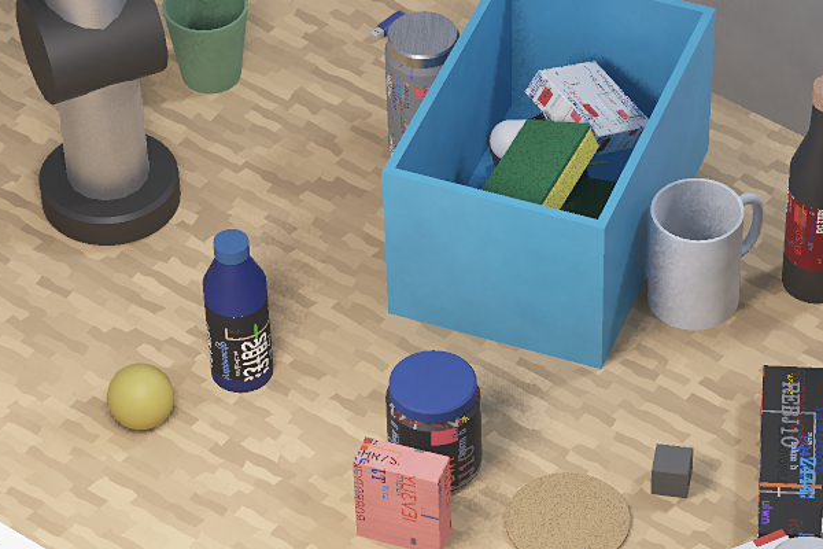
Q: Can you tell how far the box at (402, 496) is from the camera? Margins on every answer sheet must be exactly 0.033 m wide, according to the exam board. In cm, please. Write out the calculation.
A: True span ≈ 8.1 cm
Edges: (354, 484), (450, 507)
Span in the image = sqrt((450 - 354)^2 + (507 - 484)^2) = 99 px
Focal length ≈ 3550 px
Distance from the camera = focal length * true span / span in the image = 3550 * 8.1 / 99 = 290.5 cm
